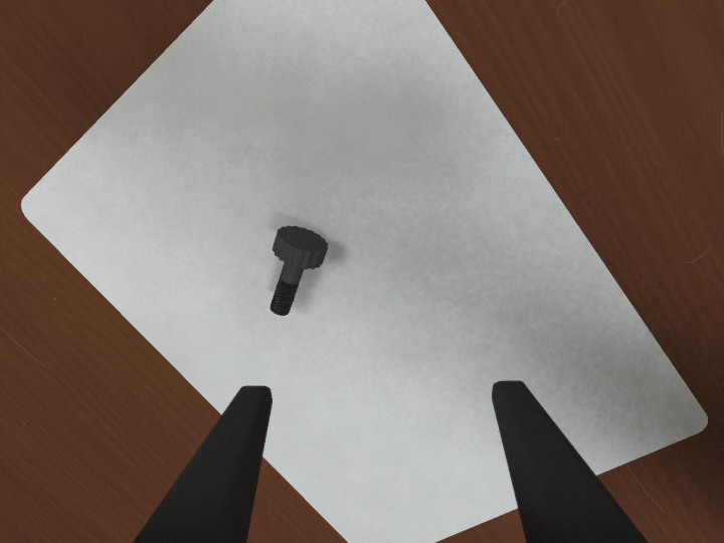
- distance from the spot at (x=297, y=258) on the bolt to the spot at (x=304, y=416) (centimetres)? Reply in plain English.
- The spot at (x=297, y=258) on the bolt and the spot at (x=304, y=416) are 10.9 cm apart.
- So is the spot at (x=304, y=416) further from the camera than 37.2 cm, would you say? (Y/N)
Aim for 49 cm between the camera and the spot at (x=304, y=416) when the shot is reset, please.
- N
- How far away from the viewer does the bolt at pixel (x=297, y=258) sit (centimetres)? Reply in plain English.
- The distance between the lens and the bolt at pixel (x=297, y=258) is 24 cm.
